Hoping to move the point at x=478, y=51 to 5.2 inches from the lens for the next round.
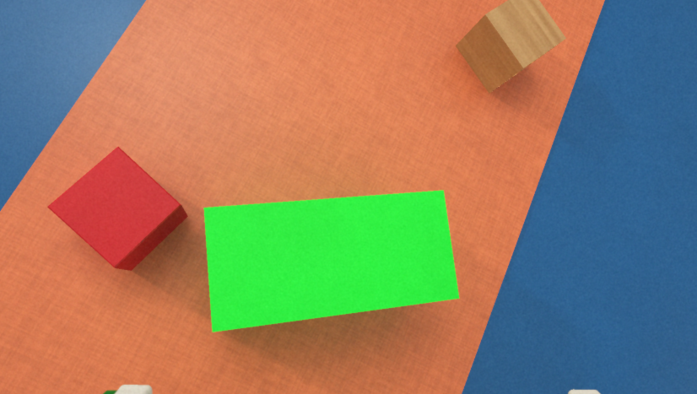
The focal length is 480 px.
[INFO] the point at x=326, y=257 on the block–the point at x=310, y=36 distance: 5.3 inches
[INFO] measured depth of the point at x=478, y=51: 10.7 inches
